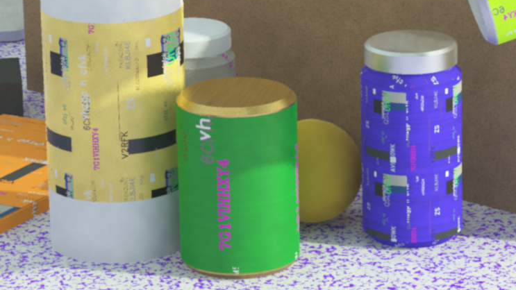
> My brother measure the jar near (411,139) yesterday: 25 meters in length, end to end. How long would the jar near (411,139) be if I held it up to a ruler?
It looks closer to 0.14 meters, so I'd double-check that 25 meters.
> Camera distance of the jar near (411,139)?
1.93 meters.
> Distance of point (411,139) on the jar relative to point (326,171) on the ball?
0.07 meters.
